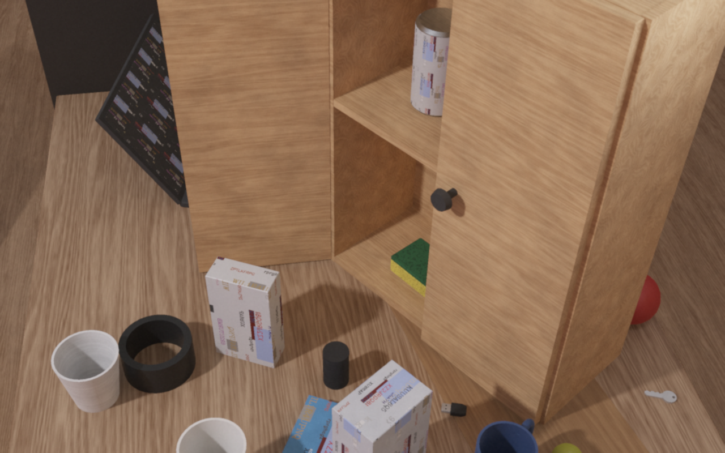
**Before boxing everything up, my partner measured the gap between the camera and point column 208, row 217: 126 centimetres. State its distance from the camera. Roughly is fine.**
126 centimetres

